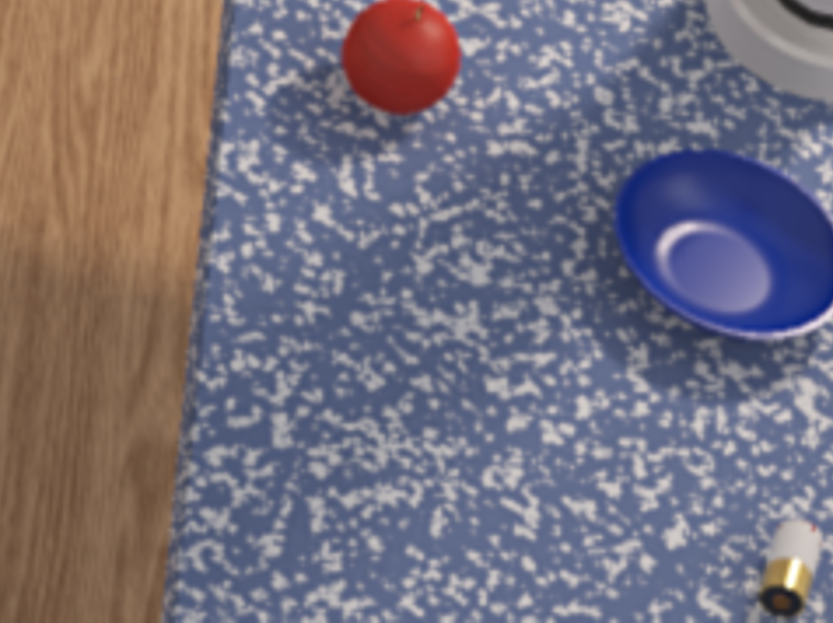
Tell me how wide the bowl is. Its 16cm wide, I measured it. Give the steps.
Physical span: about 16.0 cm (given)
No estimate is needed, so the answer is 16.0 cm.
